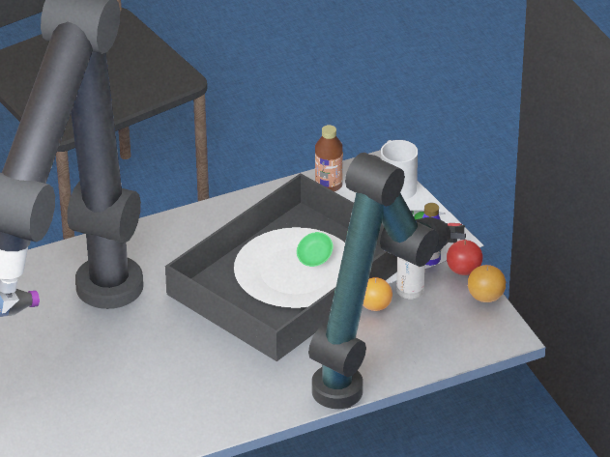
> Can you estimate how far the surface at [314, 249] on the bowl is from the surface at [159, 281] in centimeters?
Around 32 centimeters, point to point.
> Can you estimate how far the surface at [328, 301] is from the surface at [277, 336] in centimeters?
About 15 centimeters apart.
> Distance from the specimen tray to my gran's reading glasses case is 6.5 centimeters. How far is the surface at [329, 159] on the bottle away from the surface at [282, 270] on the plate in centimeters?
About 29 centimeters.
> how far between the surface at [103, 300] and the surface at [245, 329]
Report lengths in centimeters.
They're about 30 centimeters apart.
